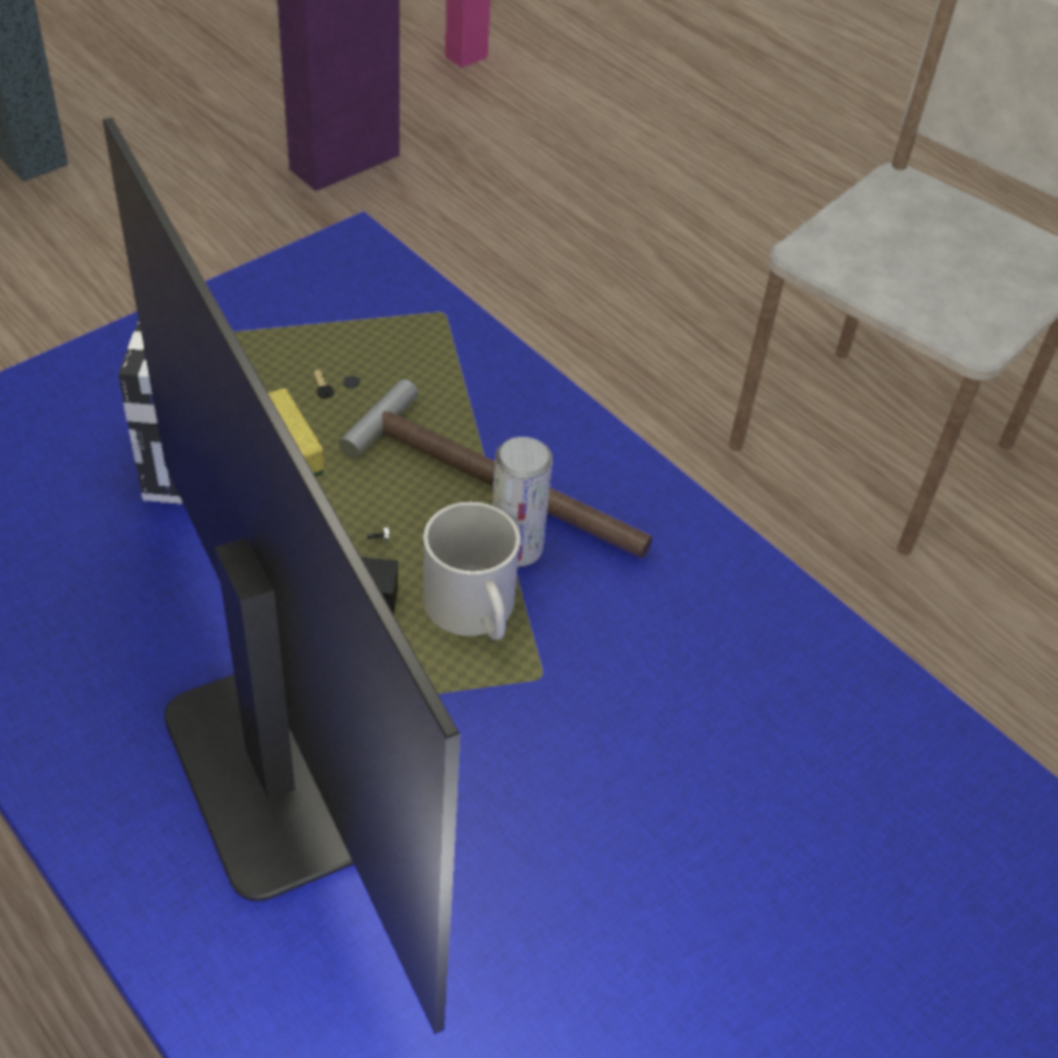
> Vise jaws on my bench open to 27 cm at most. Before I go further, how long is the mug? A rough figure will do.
The span of the mug along its longest direction is 12 cm.
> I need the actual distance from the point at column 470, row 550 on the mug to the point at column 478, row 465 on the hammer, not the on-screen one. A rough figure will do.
Between the point at column 470, row 550 on the mug and the point at column 478, row 465 on the hammer, the distance is 12 cm.
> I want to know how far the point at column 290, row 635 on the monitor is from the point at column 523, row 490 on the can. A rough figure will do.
The direct distance between the point at column 290, row 635 on the monitor and the point at column 523, row 490 on the can works out to 36 cm.
